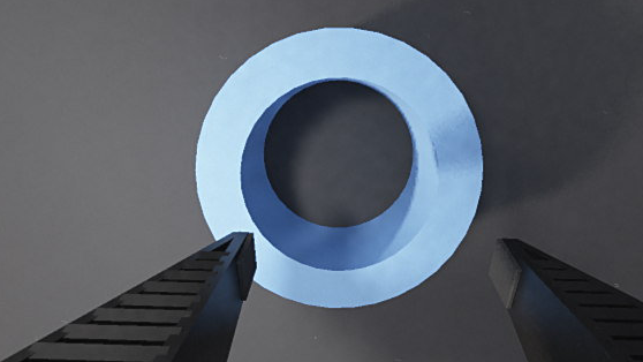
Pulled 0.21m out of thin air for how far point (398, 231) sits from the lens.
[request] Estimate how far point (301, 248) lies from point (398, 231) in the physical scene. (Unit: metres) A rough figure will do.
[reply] 0.04m.
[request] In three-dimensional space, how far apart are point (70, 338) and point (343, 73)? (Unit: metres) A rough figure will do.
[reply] 0.11m.
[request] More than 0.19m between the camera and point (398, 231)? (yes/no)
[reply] No.
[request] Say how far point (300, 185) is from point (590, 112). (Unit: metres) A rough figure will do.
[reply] 0.15m.
